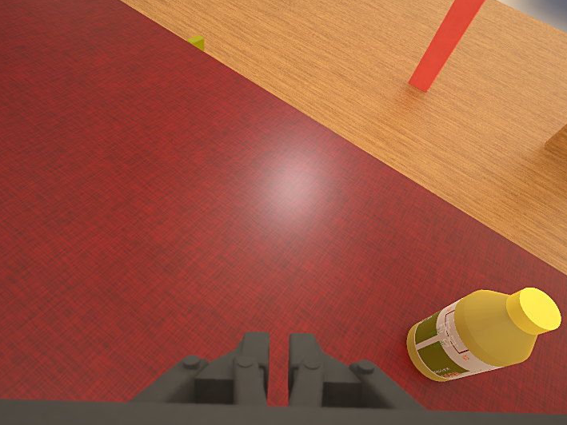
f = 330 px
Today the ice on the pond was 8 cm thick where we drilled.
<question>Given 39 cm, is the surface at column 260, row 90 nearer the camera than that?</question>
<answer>no</answer>
